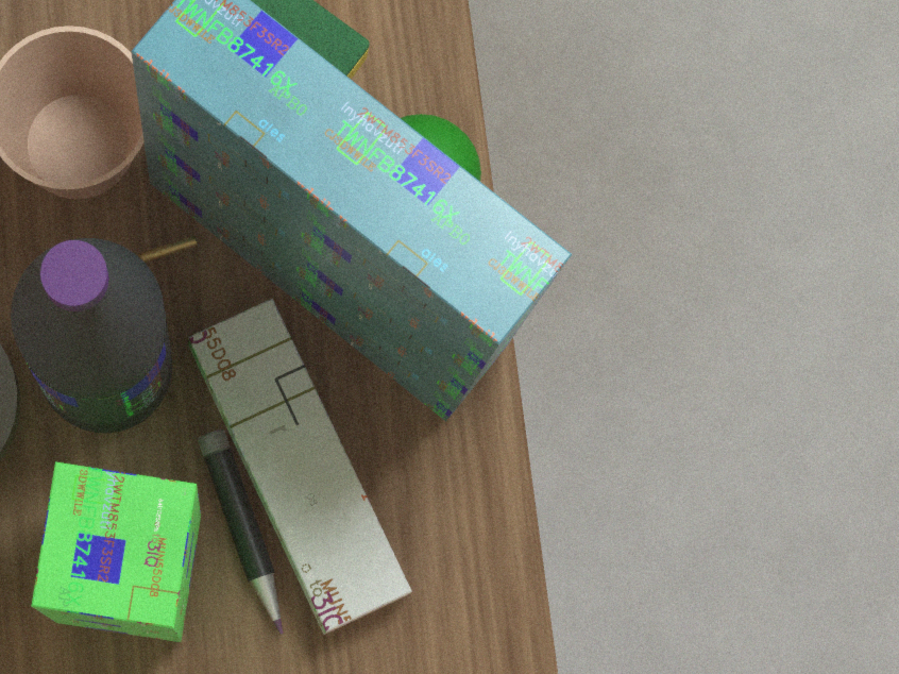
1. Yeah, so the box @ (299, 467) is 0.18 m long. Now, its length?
0.18 m
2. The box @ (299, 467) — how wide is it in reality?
0.05 m
